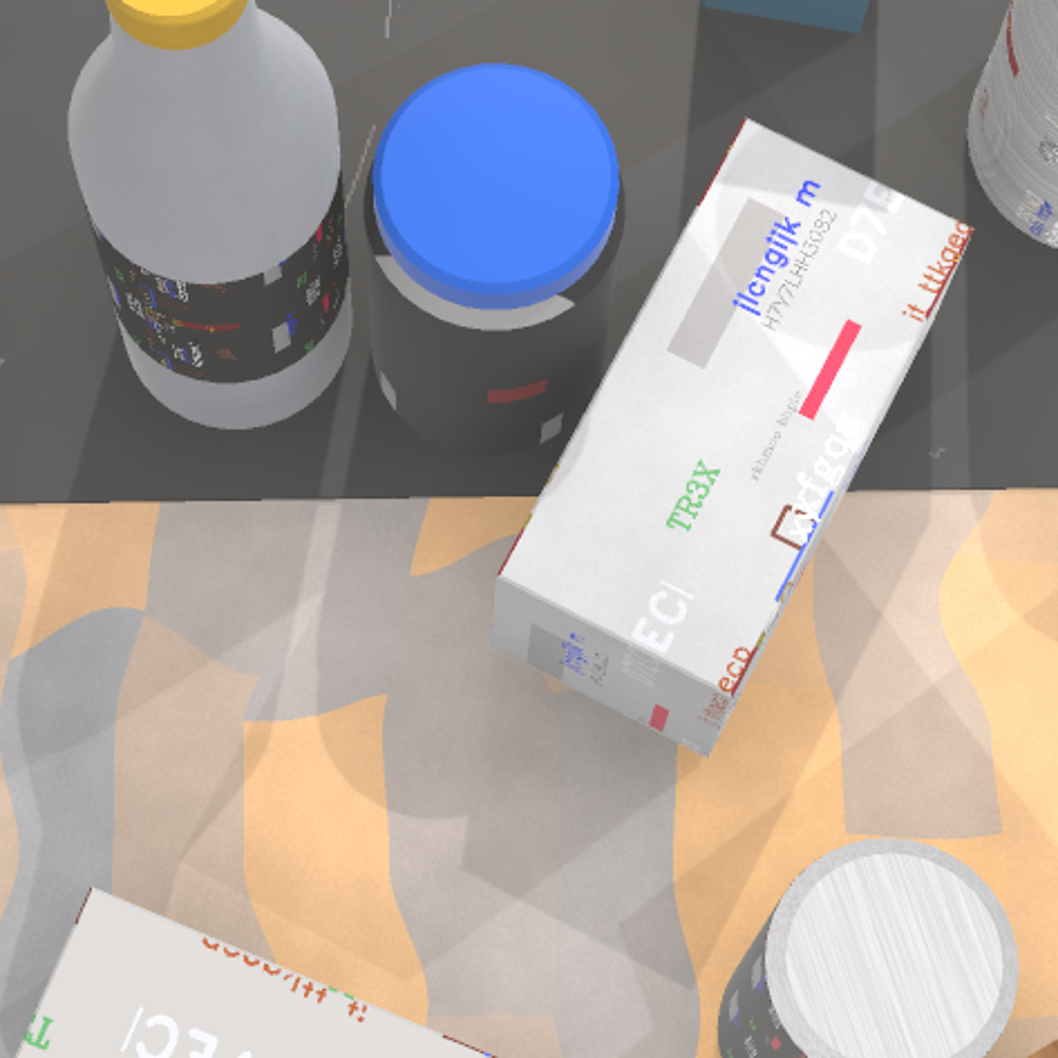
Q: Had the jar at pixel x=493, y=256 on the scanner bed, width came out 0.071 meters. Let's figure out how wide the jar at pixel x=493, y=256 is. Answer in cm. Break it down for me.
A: Physical size ≈ 7.1 cm (as stated)
Answer: 7.1 cm
